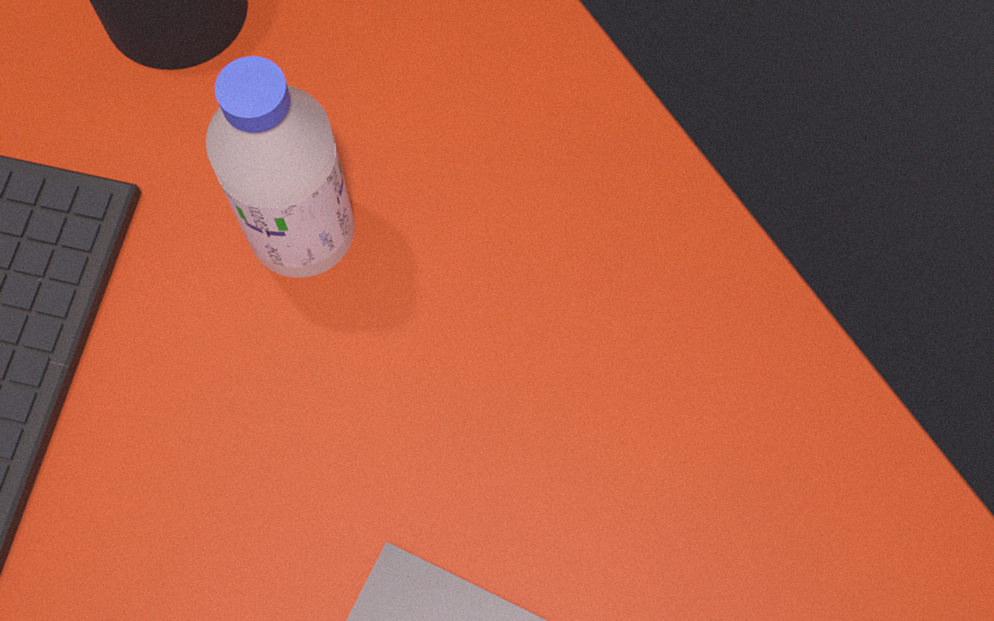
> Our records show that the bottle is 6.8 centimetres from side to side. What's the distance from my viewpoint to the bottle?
about 62.6 centimetres
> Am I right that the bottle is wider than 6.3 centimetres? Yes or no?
yes
